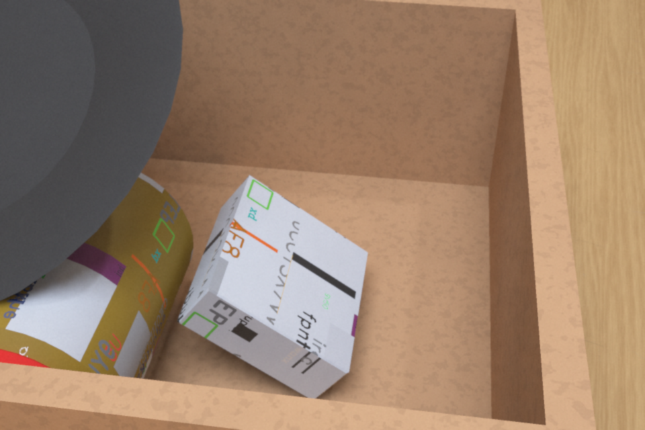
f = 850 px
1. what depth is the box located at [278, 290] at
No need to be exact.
That's 38 centimeters.
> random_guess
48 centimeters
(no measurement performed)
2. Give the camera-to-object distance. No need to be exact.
I'd say 38 centimeters.
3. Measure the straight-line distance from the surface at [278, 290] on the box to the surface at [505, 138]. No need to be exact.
It's about 15 centimeters.
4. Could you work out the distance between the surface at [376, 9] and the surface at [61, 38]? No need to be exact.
Somewhere around 17 centimeters.
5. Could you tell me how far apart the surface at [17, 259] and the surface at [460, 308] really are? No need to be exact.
Roughly 22 centimeters in a straight line.
